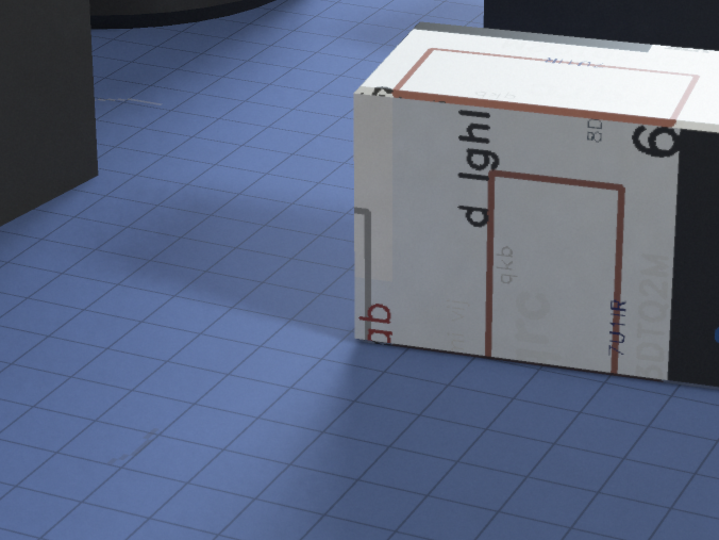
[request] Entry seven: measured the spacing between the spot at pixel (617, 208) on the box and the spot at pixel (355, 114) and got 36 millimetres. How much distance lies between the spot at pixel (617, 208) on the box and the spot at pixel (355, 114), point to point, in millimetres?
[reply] The segment joining the spot at pixel (617, 208) on the box and the spot at pixel (355, 114) has a length of 36 millimetres.
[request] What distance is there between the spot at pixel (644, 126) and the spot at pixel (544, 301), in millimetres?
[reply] Measured point to point, the spot at pixel (644, 126) and the spot at pixel (544, 301) are 29 millimetres apart.
